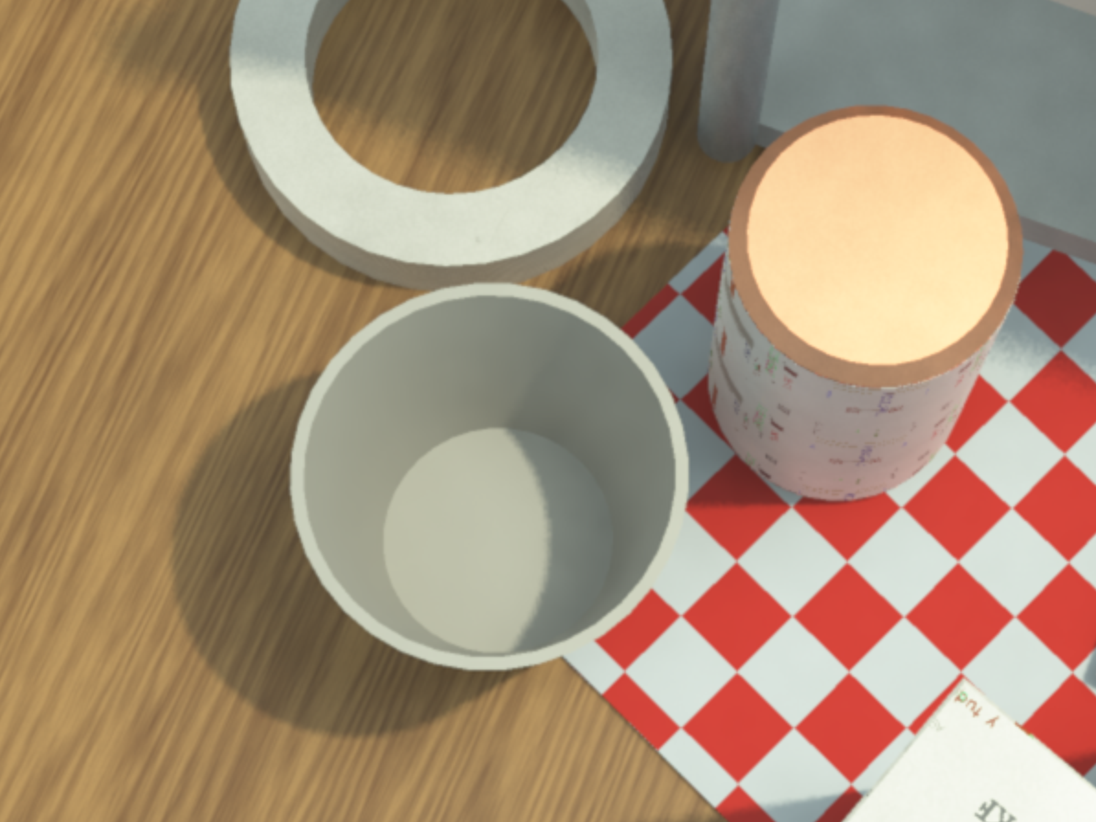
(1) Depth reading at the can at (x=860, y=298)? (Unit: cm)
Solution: ~68.1 cm
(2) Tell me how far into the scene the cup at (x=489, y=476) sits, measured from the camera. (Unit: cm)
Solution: ~78.7 cm
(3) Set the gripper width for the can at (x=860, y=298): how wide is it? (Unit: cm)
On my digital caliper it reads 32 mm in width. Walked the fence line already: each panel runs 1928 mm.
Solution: 3.2 cm
